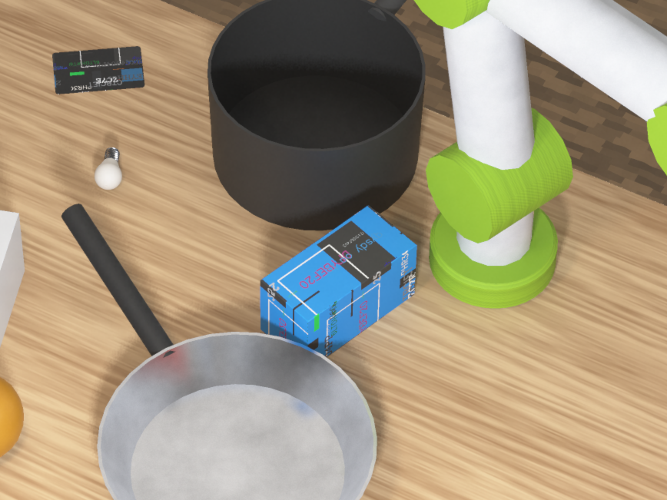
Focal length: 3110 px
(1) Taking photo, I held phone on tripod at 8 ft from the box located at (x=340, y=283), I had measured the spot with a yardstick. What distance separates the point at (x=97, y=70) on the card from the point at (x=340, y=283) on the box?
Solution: 1 ft
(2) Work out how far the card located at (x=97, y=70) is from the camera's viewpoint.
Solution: 9 ft.
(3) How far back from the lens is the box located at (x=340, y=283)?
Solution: Depth: 8 ft.
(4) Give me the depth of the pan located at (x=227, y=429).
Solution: Depth: 8 ft.
